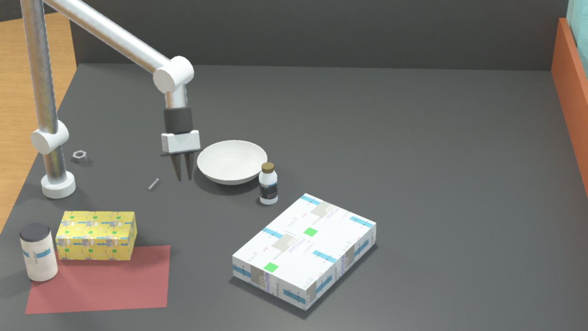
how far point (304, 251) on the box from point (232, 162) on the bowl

0.47m

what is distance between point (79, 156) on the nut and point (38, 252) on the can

0.47m

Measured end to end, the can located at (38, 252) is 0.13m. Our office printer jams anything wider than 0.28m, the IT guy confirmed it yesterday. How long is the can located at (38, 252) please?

0.13m

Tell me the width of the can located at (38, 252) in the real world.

0.06m

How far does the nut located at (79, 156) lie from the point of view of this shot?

2.58m

